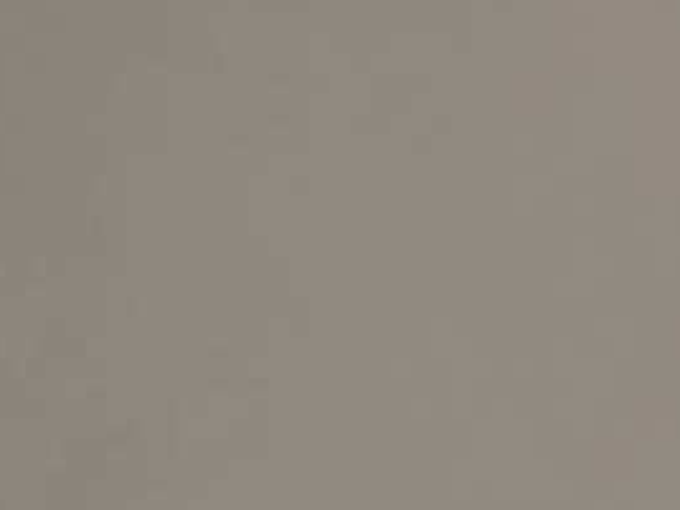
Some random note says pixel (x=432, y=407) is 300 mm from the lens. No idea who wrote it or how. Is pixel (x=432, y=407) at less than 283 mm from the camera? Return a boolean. True
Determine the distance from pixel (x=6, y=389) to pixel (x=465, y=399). 79 mm.
